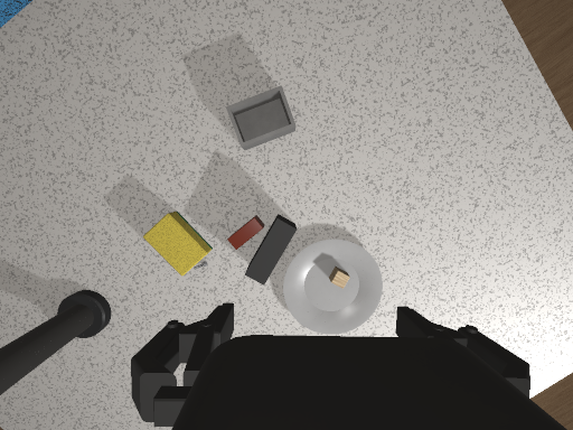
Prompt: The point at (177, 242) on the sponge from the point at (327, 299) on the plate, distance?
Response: approx. 302 millimetres

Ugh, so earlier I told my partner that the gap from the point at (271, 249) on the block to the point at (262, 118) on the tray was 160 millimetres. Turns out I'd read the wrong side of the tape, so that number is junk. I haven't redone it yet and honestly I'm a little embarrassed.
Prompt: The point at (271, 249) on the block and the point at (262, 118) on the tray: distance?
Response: approx. 233 millimetres

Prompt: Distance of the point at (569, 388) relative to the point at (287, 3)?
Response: approx. 2306 millimetres

